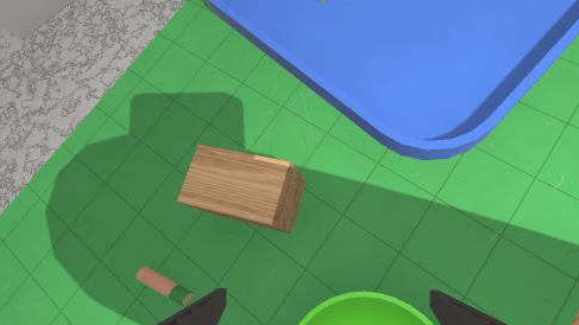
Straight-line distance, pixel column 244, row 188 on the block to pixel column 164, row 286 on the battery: 0.101 meters.
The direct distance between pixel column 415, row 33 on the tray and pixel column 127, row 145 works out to 0.266 meters.
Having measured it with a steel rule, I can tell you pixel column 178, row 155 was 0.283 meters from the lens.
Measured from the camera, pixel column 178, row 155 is 0.283 meters away.
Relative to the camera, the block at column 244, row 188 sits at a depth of 0.203 meters.
